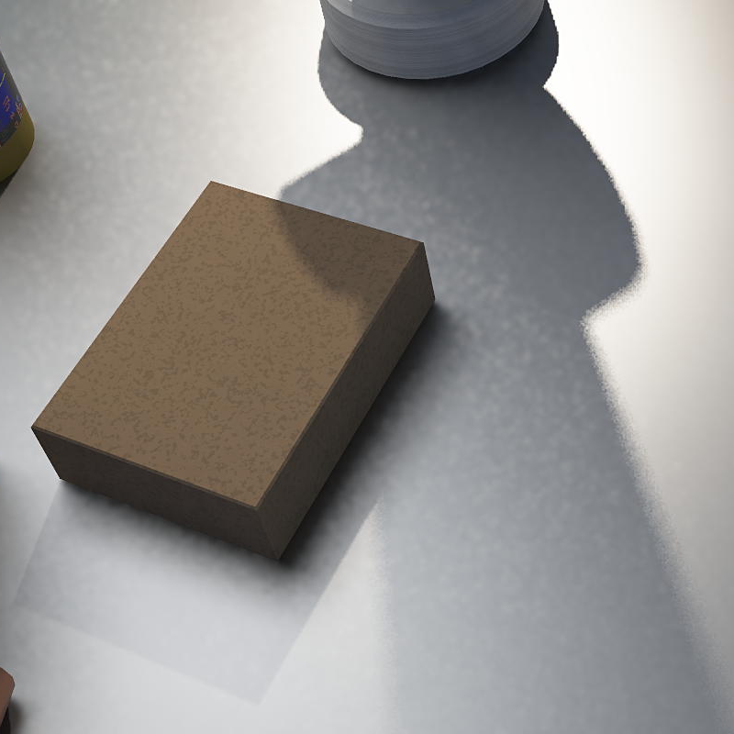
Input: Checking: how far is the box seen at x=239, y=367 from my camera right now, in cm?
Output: 56 centimetres
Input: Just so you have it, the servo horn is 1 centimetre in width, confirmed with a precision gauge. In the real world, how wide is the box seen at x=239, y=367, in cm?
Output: 9.5 centimetres
